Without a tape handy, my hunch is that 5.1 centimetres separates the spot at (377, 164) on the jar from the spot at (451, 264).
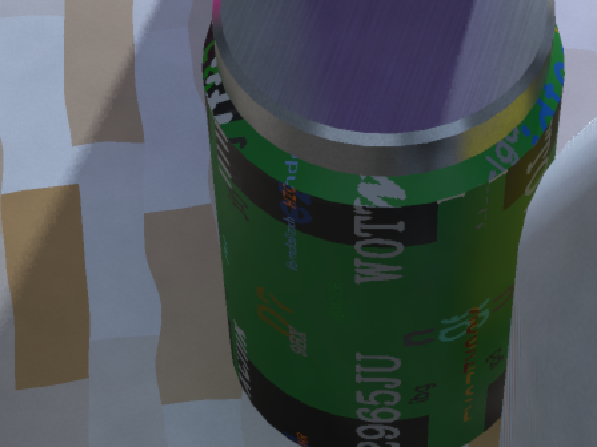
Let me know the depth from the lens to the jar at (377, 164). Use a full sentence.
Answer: The distance between the lens and the jar at (377, 164) is 47.1 centimetres.
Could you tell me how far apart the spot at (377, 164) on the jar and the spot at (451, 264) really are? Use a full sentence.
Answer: From the spot at (377, 164) on the jar to the spot at (451, 264) it is 4.3 centimetres.
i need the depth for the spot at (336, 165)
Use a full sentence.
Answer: Relative to the camera, the spot at (336, 165) sits at a depth of 47.4 centimetres.
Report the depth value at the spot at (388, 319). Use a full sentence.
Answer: In camera coordinates, the spot at (388, 319) has a depth of 51.8 centimetres.
